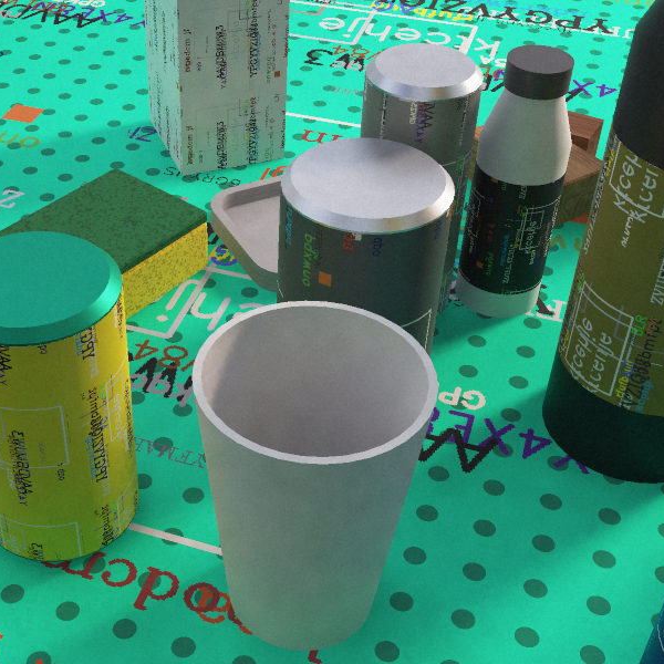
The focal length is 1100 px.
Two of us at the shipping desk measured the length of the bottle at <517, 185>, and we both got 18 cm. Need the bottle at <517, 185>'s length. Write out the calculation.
Real size ≈ 18.0 cm (your figure)
No estimate is needed, so the answer is 18.0 cm.
